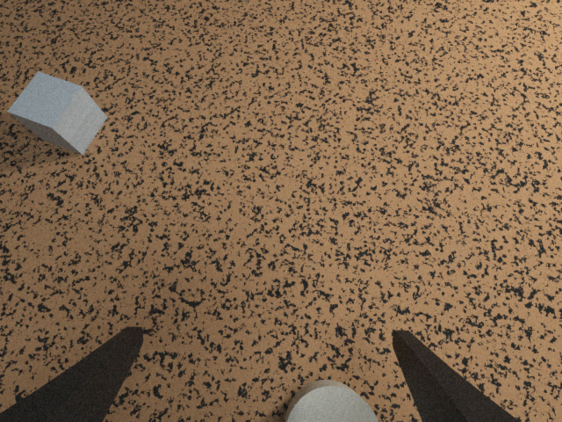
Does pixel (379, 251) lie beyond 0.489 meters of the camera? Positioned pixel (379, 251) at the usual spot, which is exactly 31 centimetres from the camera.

No

